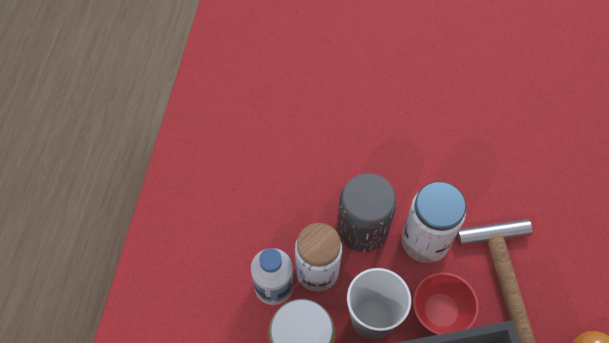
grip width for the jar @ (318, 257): 6.1 centimeters.
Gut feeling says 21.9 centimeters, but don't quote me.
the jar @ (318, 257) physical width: 6.1 centimeters.
